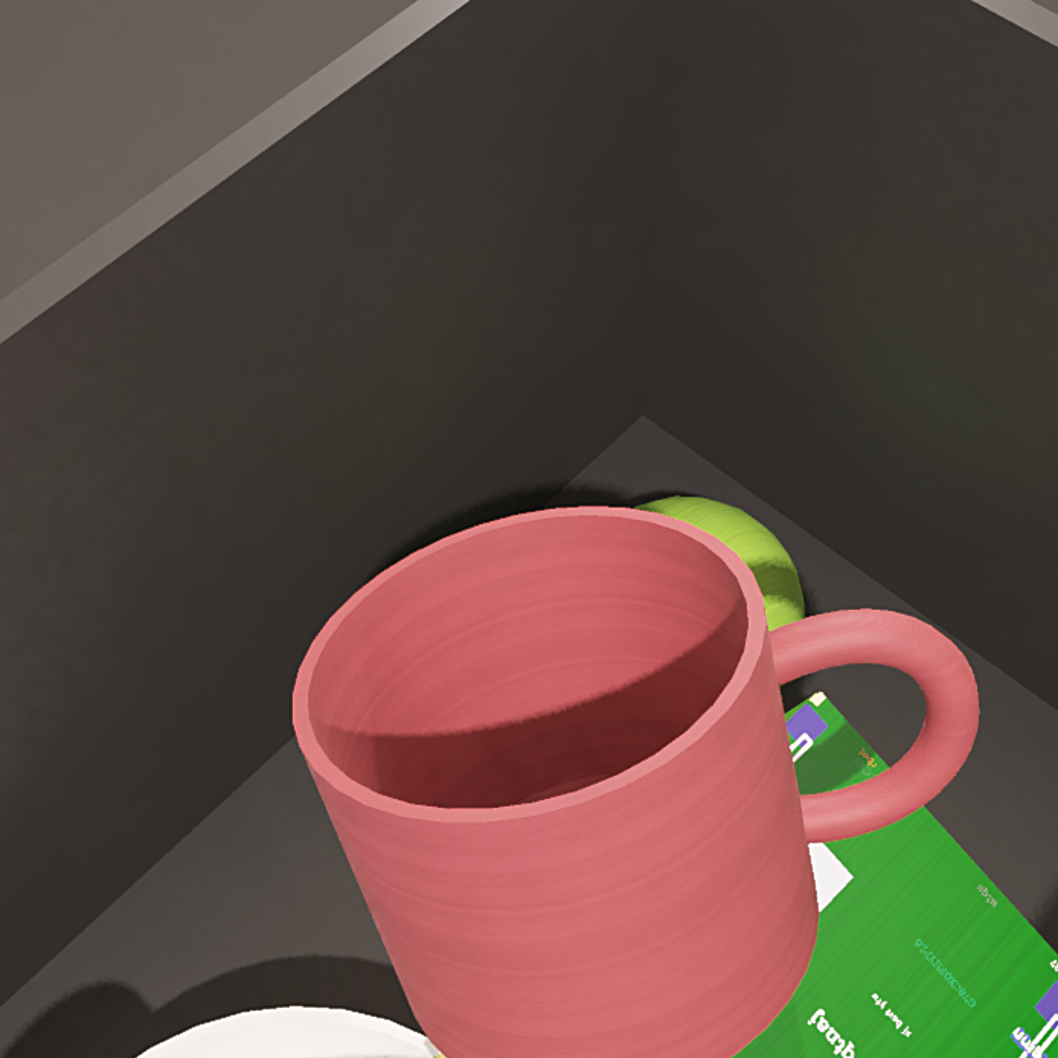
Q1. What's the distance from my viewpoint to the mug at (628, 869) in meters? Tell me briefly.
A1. The distance from the camera to the mug at (628, 869) is 0.27 m.

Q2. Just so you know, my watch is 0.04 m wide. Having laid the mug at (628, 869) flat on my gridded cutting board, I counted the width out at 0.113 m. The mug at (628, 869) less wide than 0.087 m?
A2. no

